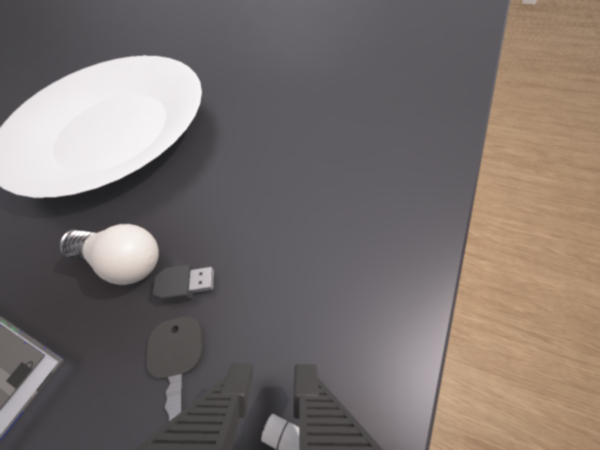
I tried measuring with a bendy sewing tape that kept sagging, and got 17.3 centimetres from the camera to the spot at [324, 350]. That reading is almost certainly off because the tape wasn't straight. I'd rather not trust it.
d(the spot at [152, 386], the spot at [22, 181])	17.8 centimetres
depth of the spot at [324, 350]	15 centimetres
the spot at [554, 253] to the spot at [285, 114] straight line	119.8 centimetres
